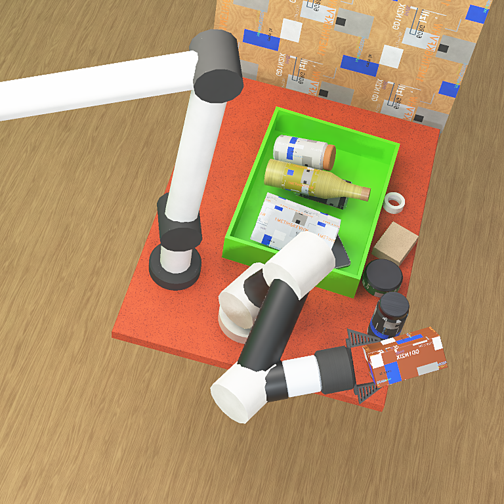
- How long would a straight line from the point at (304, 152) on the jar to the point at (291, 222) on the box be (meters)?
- About 0.2 metres
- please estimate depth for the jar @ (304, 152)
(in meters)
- About 2.51 metres
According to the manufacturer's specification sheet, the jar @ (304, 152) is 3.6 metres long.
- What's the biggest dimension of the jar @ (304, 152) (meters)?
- I think there's been a mix-up: it looks like 0.14 metres, not 3.6 metres.
